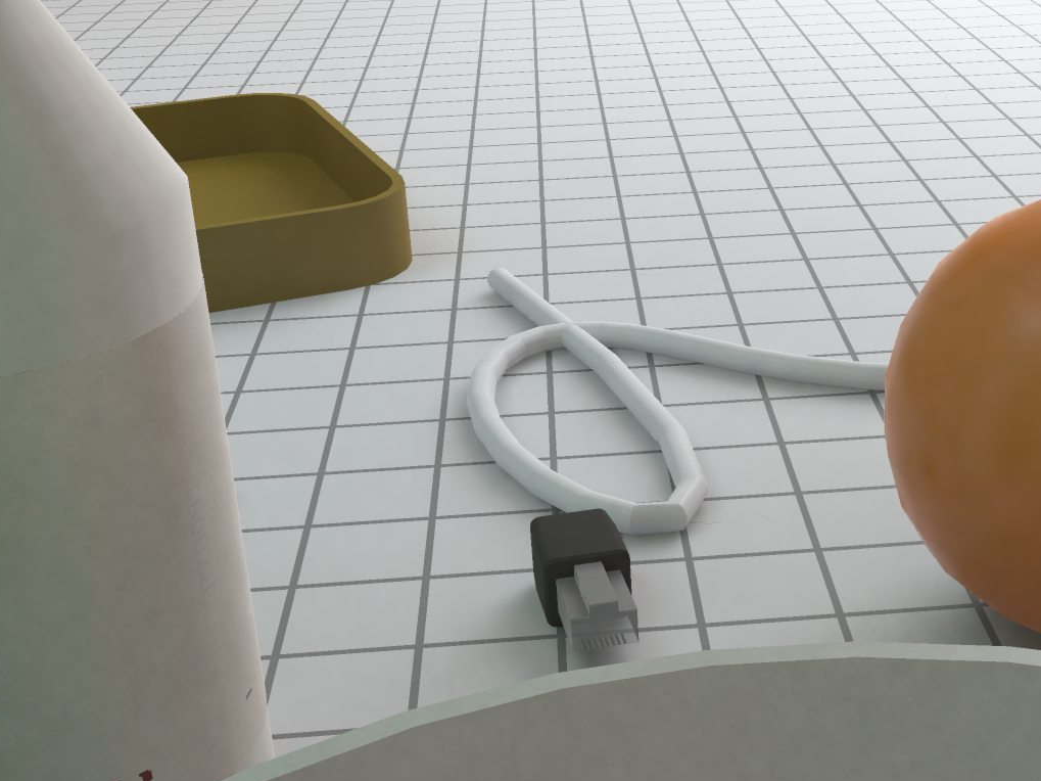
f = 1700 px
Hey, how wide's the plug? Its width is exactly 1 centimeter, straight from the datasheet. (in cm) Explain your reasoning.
Physical size = 1.0 cm (given)
No estimate is needed, so the answer is 1.0 cm.
